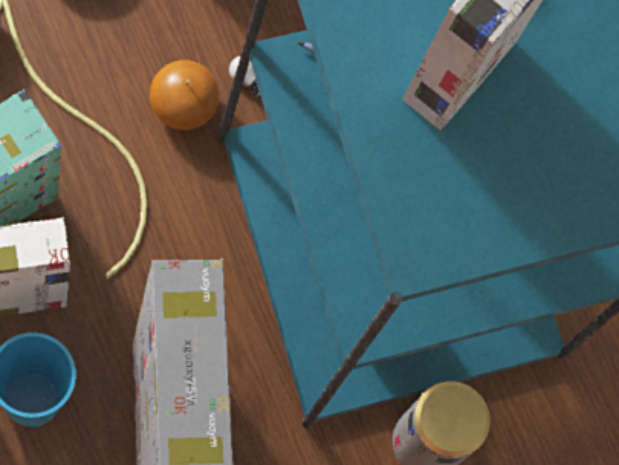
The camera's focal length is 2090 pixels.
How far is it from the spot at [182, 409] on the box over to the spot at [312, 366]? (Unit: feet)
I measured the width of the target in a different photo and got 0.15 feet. about 1.1 feet
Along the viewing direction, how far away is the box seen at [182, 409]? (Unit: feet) about 5.2 feet
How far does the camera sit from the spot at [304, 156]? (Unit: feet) about 5.6 feet
